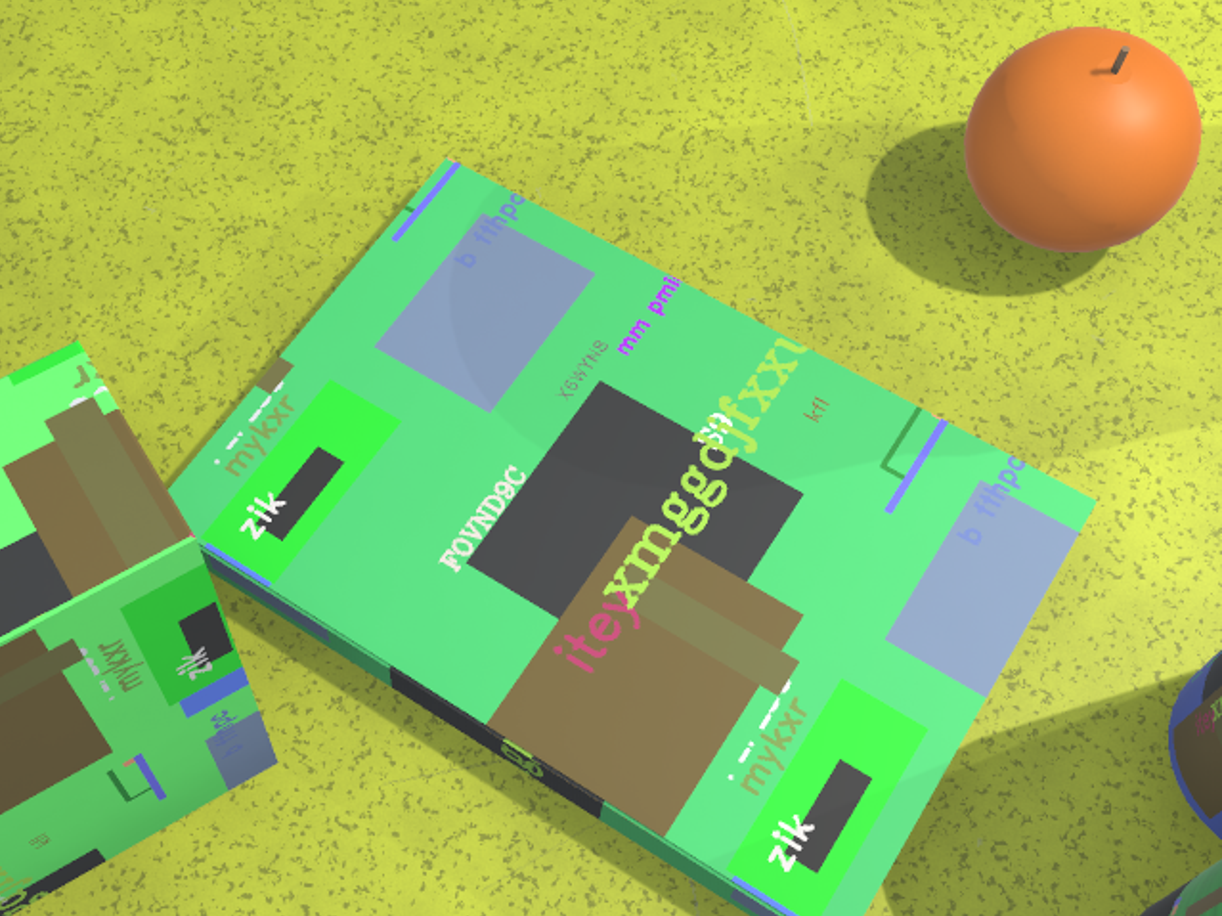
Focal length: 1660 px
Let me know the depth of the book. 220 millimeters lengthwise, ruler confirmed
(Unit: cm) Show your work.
Physical size ≈ 22.0 cm (as stated)
Endpoints: (285, 351), (965, 734)
Size in pixels = √((965 − 285)² + (734 − 351)²) = 780 px
Depth = focal length × physical size / size in pixels = 1660 × 22.0 / 780 = 46.8 cm
